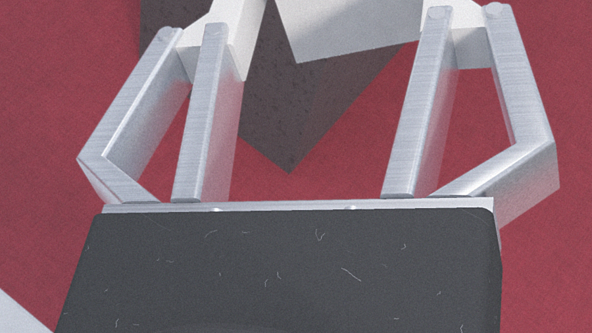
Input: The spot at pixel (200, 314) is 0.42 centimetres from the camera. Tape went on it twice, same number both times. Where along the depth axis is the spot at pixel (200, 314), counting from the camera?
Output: I think there's been a mix-up: it looks like 23.6 centimetres, not 0.42 centimetres.
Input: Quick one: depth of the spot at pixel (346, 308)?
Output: 22.8 centimetres
